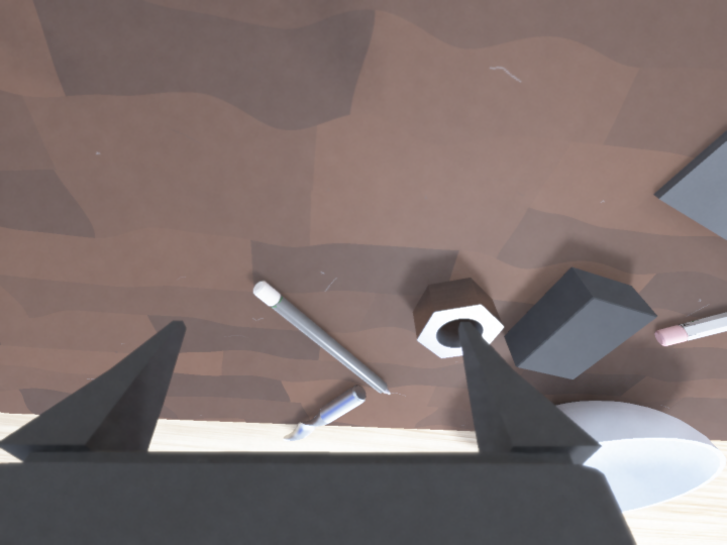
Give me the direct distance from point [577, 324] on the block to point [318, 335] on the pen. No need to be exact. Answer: 14 centimeters
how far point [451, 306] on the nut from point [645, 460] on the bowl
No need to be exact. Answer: 27 centimeters
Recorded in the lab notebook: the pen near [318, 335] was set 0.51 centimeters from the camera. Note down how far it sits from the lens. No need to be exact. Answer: That 0.51 centimeters doesn't fit this picture. I'd estimate 20 centimeters.
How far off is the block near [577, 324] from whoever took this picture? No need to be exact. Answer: 17 centimeters
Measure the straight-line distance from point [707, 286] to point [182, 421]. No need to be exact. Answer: 36 centimeters
